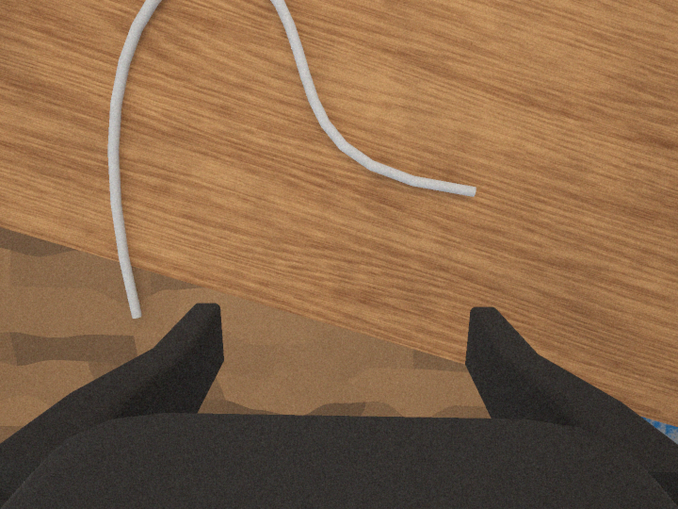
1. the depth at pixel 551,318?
33.1 centimetres.
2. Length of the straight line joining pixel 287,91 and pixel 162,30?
8.5 centimetres.
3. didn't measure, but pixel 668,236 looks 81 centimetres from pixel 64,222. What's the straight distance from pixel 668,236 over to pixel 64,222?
41.3 centimetres.
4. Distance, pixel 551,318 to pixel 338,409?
17 centimetres.
